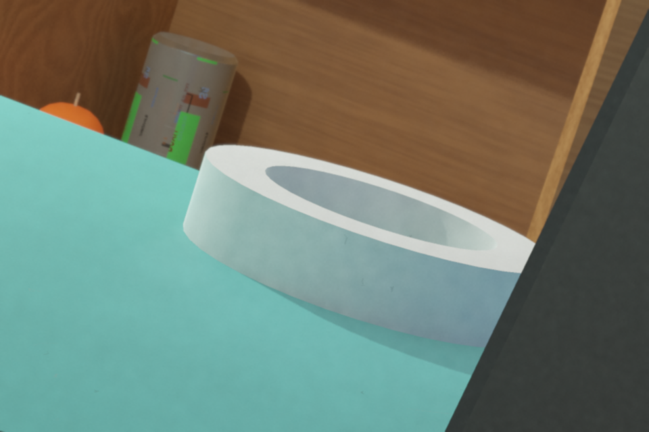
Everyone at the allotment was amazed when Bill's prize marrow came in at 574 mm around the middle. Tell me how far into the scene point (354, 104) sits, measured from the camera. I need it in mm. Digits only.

1877

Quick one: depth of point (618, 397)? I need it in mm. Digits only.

366

